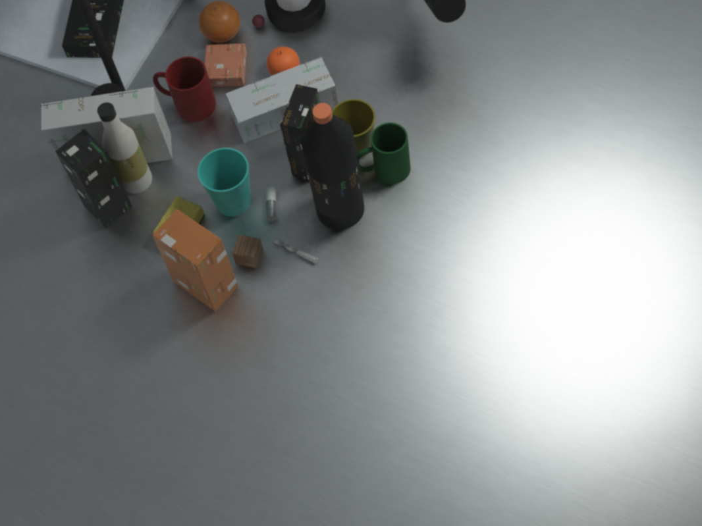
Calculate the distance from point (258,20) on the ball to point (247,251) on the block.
0.52 m
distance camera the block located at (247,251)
2.31 m
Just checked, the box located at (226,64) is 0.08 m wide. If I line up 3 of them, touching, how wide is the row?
0.24 m
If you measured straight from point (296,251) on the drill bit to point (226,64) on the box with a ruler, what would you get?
0.45 m
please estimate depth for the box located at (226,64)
2.63 m
